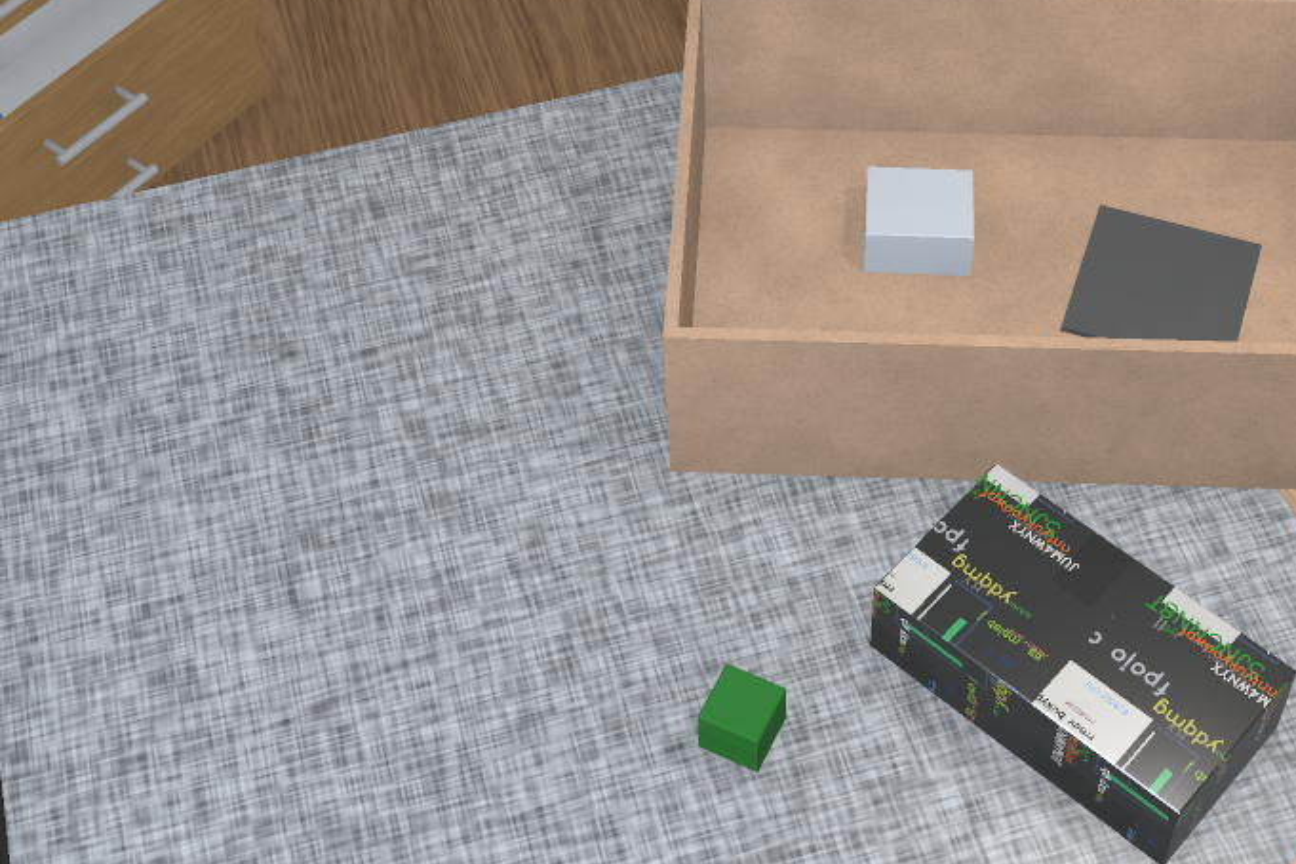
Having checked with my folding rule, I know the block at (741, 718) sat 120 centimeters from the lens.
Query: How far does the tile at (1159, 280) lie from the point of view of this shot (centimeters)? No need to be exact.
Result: 142 centimeters
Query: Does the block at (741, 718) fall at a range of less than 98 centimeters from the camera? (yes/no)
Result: no
